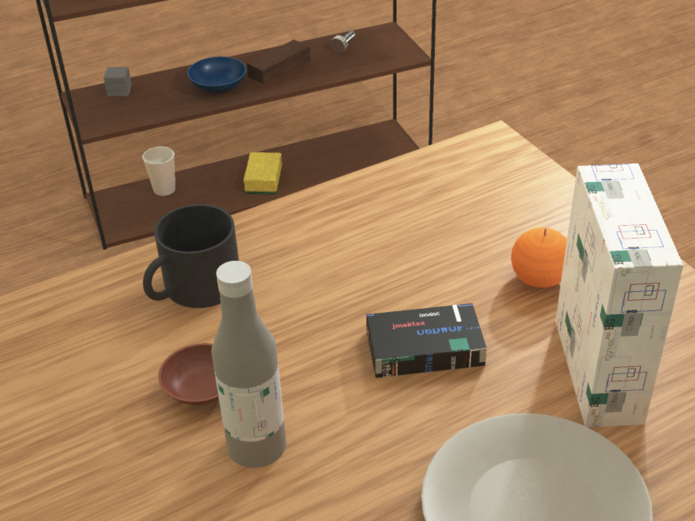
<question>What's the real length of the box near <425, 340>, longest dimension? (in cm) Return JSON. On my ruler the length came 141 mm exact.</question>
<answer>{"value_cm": 14.1}</answer>
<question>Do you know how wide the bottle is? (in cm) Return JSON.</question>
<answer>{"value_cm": 6.7}</answer>
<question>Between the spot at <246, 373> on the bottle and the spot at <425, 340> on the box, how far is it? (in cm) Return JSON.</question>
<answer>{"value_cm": 28.6}</answer>
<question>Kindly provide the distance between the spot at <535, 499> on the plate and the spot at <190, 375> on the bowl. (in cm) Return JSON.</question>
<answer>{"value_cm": 44.9}</answer>
